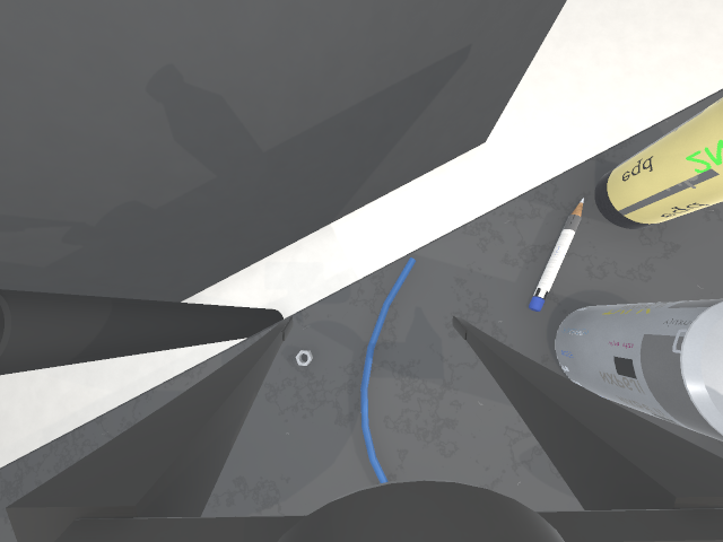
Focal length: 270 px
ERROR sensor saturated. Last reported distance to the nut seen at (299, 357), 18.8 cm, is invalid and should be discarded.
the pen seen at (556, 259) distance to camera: 24.1 cm
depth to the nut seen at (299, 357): 25 cm
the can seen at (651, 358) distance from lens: 14.9 cm
